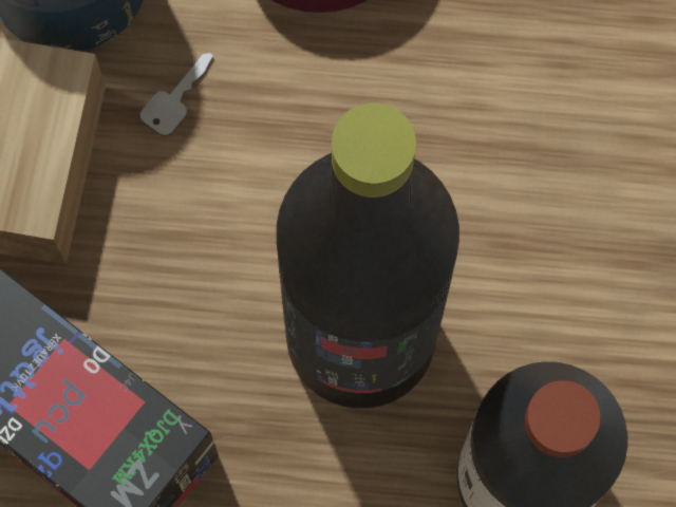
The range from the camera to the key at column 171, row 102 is 99.4 cm.
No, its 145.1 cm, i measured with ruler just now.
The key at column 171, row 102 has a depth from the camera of 145.1 cm.
